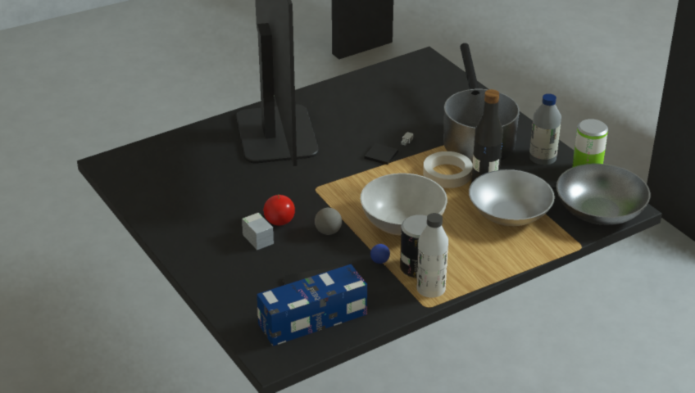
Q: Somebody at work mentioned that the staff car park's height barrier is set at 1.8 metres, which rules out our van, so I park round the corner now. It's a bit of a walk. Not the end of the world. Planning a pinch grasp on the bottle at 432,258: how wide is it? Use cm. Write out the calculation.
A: Depth: about 243.5 cm
Endpoints: (418, 254), (446, 256)
Span in the image = sqrt((446 - 418)^2 + (256 - 254)^2) = 28 px
Focal length: about 1270 px
Real span = depth * span in the image / focal length = 243.5 * 28 / 1270 = 5.4 cm
